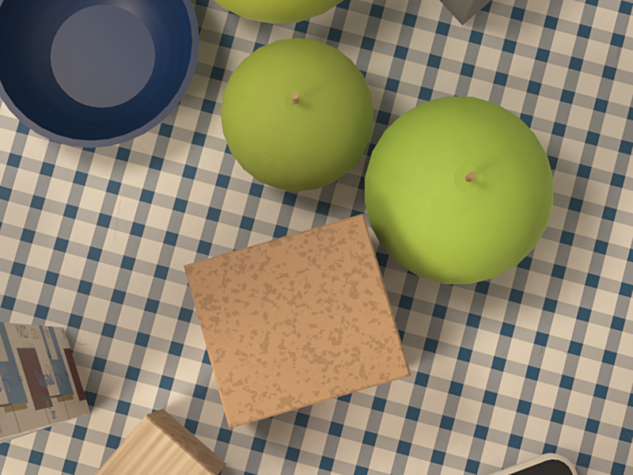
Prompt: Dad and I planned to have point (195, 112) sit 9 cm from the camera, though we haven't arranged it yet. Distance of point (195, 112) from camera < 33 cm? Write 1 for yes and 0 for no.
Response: 0

